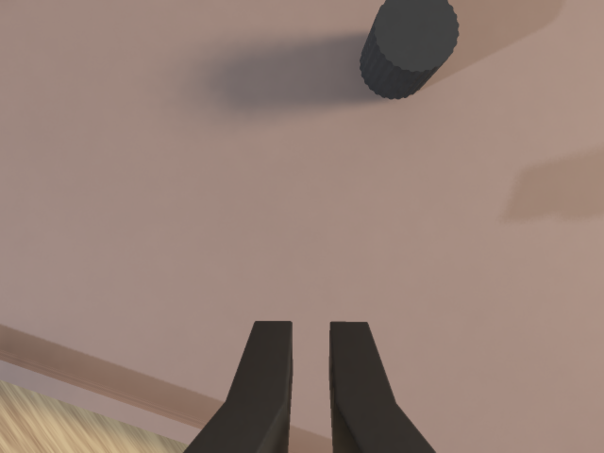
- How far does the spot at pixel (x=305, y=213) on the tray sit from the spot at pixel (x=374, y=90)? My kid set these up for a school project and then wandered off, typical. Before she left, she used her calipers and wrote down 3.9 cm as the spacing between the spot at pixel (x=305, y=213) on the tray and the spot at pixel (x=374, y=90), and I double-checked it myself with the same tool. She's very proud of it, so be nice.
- 3.9 cm
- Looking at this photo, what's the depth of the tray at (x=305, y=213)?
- Approx. 14.3 cm
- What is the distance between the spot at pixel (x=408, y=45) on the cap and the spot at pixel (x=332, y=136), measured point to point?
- Approx. 3.4 cm
